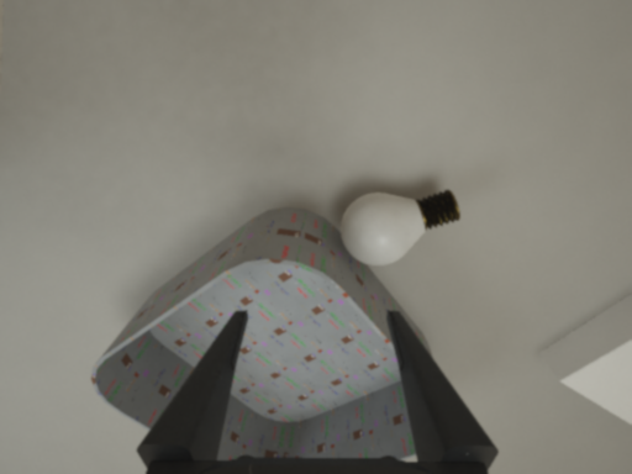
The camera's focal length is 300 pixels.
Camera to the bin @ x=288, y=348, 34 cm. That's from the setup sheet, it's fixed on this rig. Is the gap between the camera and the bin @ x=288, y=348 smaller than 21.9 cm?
No.
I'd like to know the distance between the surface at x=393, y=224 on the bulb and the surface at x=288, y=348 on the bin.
About 20.7 cm.
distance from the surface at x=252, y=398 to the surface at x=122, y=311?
About 18.8 cm.
